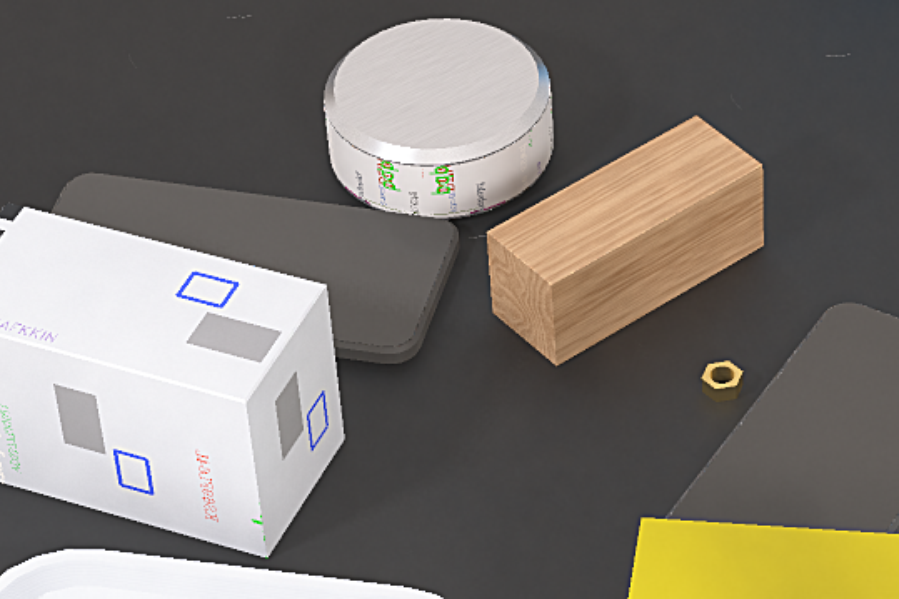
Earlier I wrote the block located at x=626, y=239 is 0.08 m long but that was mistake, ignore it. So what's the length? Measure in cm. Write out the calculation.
Distance ≈ 136.7 cm
Opposite edges: (496, 313), (758, 163)
Span in pixels = √((758 - 496)² + (313 - 163)²) = 302 px
Focal length ≈ 3790 px
Real span = distance × span in pixels / focal length = 136.7 × 302 / 3790 = 10.9 cm
